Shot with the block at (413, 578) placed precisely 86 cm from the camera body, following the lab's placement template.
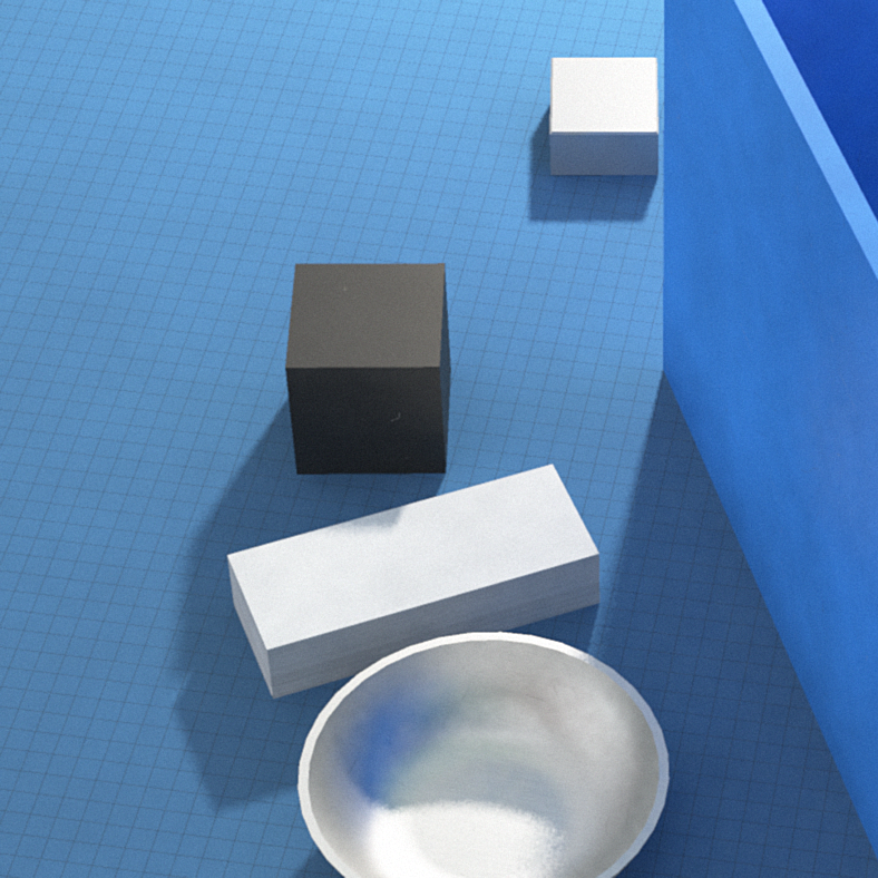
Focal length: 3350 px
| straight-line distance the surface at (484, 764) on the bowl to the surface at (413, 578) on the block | 5 cm |
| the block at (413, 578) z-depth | 86 cm |
